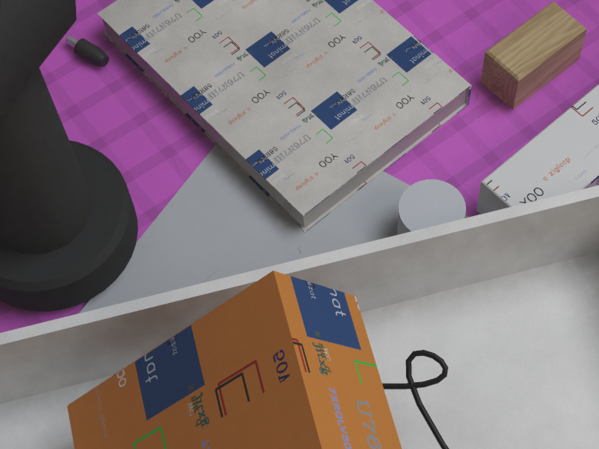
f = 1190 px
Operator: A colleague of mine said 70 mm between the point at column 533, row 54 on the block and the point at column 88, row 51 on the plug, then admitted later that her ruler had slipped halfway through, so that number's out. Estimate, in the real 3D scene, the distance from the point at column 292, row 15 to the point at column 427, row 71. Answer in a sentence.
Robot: I get 98 mm.
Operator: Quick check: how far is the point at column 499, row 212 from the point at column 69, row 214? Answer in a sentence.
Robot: That's roughly 240 mm.
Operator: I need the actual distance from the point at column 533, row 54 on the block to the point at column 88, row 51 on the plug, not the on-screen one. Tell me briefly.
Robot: Somewhere around 288 mm.
